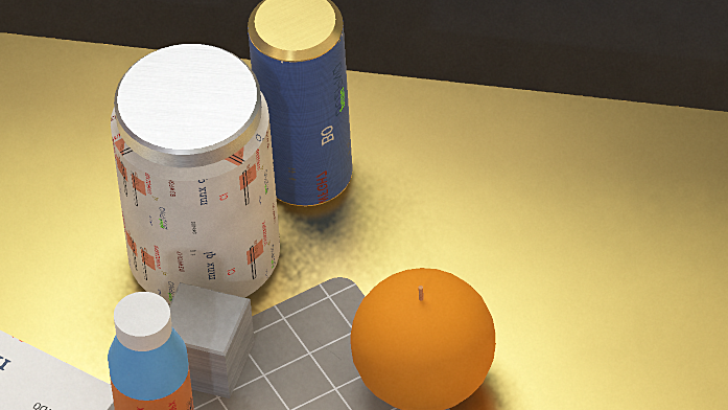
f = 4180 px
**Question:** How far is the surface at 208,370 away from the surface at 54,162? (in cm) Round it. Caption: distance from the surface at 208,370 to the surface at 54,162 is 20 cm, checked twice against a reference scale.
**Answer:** It's 20 cm.

